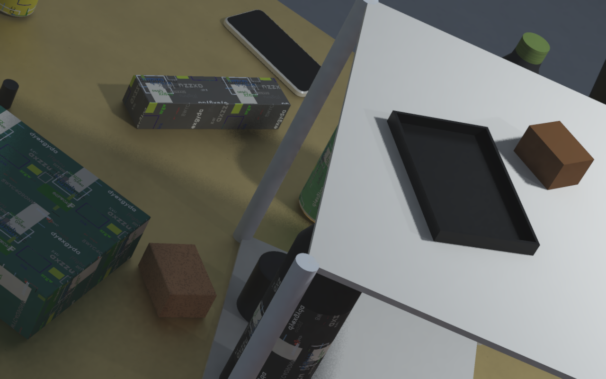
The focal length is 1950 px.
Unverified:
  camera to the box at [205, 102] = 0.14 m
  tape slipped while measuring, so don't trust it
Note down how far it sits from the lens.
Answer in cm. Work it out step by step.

Physical size ≈ 19.0 cm
Opposite edges: (122, 101), (289, 102)
Apparent size = sqrt((289 - 122)^2 + (102 - 101)^2) = 167 px
Depth = focal length * physical size / apparent size = 1950 * 19.0 / 167 = 221.9 cm
